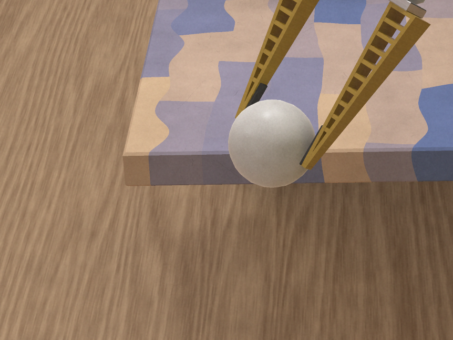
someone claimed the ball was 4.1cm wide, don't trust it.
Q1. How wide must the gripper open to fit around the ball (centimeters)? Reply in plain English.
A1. About 5.1cm.

